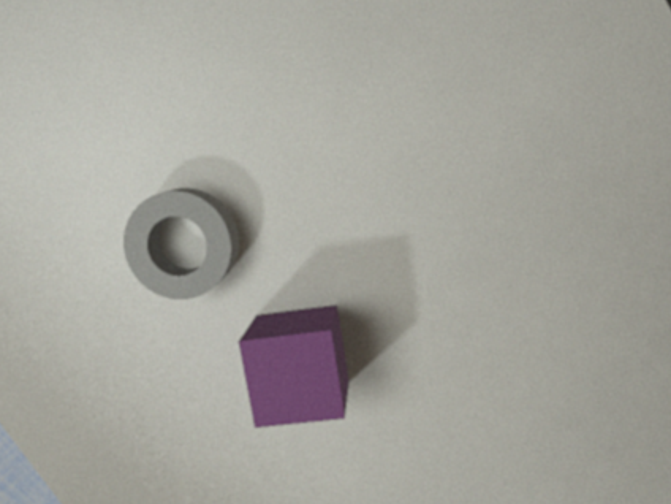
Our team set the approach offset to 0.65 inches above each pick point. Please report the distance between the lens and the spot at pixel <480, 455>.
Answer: Around 14 inches.
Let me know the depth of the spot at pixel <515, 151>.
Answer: I'd estimate 12.7 inches.
